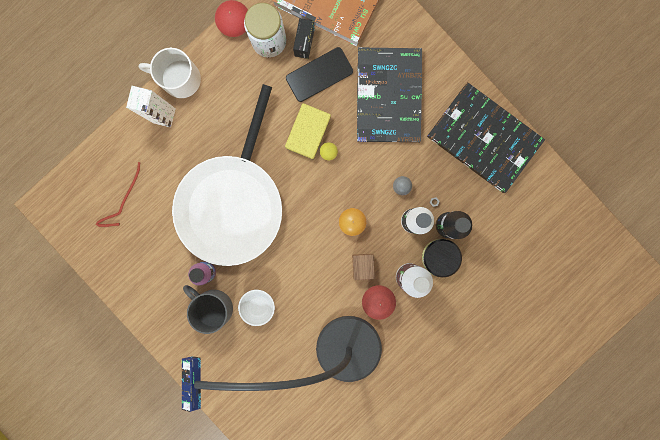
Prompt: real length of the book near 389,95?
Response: about 0.21 meters

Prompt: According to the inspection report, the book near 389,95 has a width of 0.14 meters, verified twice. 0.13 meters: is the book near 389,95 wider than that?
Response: yep

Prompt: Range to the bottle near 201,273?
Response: about 1.38 meters

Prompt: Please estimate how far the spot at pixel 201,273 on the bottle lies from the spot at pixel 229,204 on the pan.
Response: about 0.18 meters

